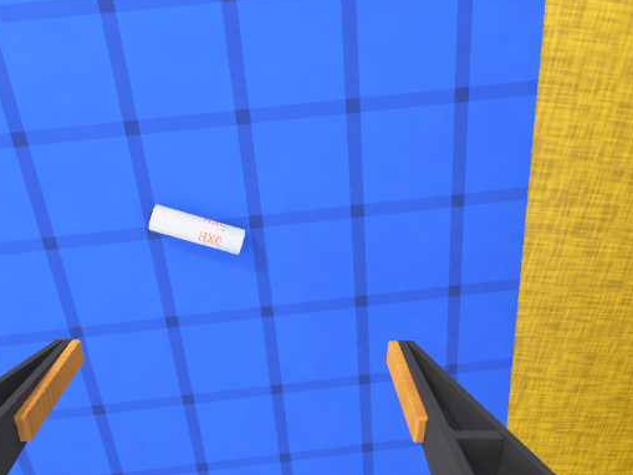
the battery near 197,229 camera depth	9.7 inches
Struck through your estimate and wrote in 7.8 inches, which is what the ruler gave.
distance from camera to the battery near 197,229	7.8 inches
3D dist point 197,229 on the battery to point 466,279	5.2 inches
